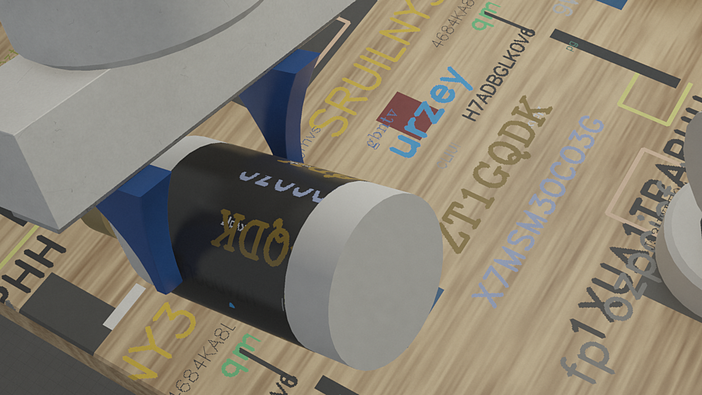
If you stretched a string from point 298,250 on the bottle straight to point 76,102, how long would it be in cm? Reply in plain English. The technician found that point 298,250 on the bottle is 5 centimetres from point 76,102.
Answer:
I'll go with the given 5 centimetres.
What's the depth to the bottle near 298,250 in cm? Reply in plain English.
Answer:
That's 20.9 centimetres.
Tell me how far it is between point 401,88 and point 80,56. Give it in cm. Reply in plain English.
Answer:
It comes to 42.8 centimetres.
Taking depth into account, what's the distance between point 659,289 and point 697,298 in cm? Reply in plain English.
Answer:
Straight line: 2.4 centimetres.
